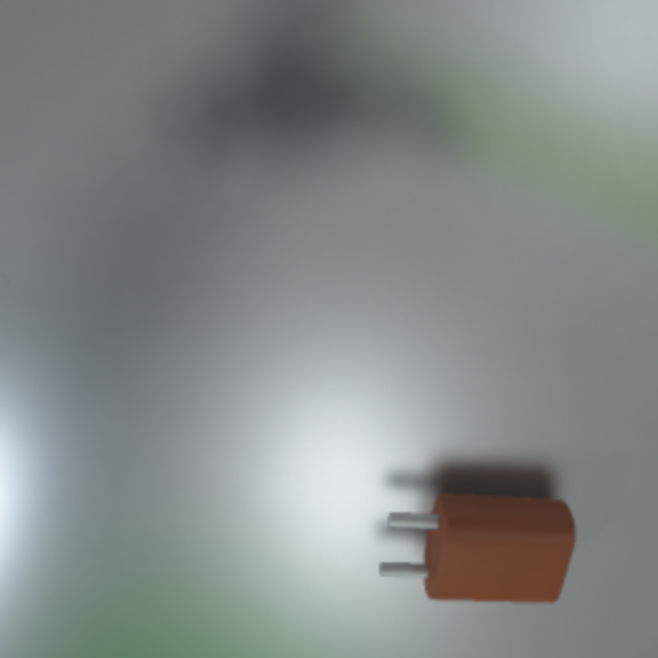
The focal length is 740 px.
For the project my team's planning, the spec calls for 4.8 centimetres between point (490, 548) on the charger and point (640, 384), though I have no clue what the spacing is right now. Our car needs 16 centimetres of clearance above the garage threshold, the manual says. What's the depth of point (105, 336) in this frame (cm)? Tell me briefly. I'd estimate 20.5 centimetres.
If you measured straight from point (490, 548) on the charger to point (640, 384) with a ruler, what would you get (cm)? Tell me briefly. About 6.6 centimetres, straight-line.
